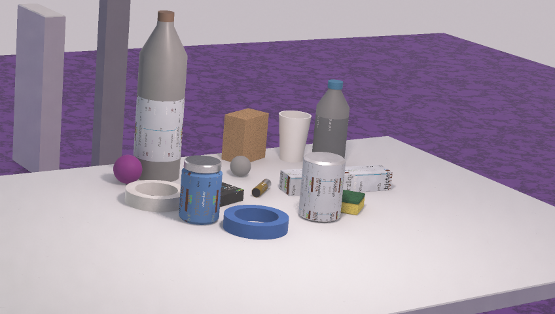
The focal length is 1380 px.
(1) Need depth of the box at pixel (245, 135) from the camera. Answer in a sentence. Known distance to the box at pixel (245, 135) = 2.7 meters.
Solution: You said it's 2.7 meters.
